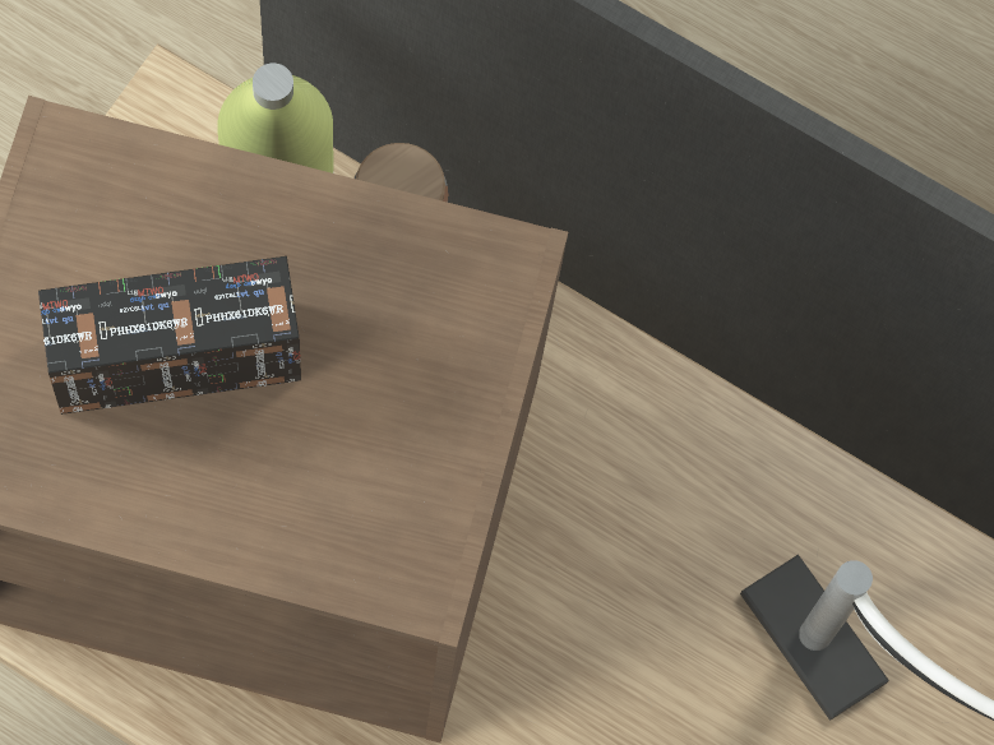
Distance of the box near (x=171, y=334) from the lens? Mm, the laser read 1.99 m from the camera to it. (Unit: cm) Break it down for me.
Depth = 199.0 cm (given)
So the depth is 199.0 cm.
